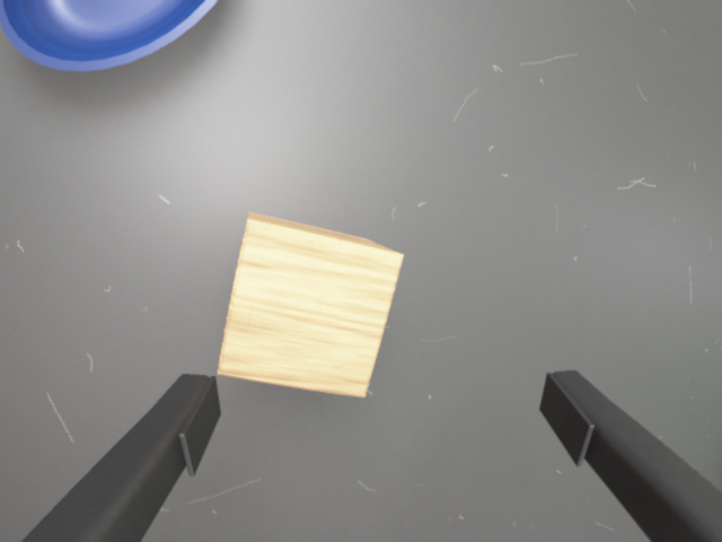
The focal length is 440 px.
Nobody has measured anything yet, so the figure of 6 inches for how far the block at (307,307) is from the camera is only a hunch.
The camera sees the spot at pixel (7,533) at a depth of 5 inches.
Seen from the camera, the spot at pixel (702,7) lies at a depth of 7 inches.
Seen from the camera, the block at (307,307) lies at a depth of 4 inches.
